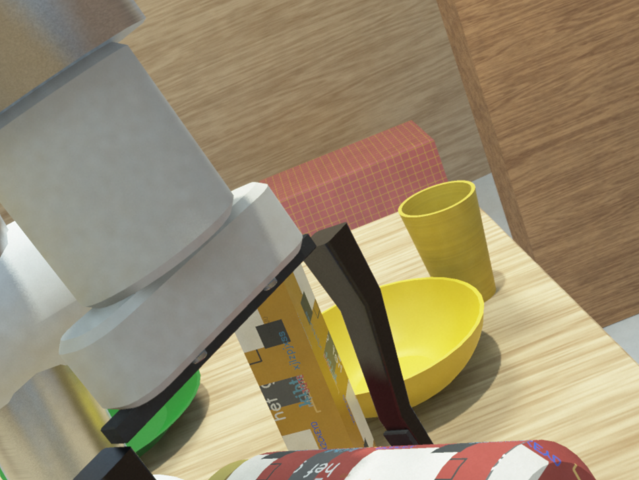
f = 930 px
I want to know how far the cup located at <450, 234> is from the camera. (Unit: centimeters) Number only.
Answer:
75
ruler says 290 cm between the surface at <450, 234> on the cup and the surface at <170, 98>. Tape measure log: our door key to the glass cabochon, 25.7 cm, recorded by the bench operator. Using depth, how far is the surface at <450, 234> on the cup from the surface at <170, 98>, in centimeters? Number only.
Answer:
290
